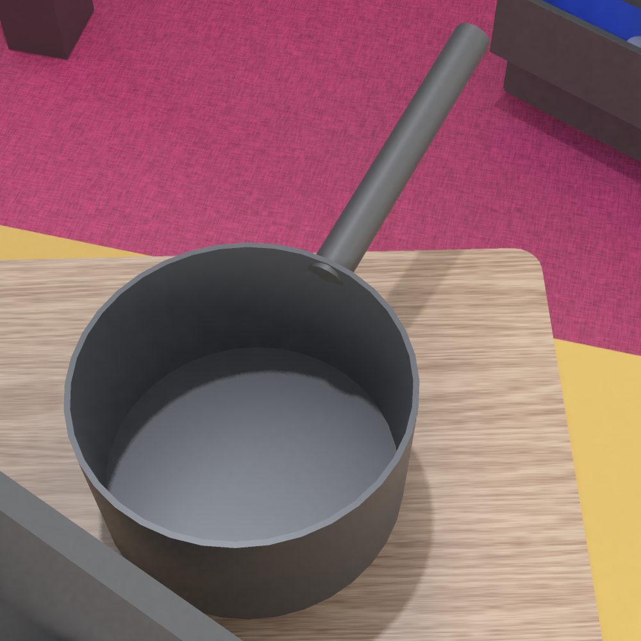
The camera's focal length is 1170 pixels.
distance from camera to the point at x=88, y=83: 1993 millimetres
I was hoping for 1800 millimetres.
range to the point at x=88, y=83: 1993 millimetres
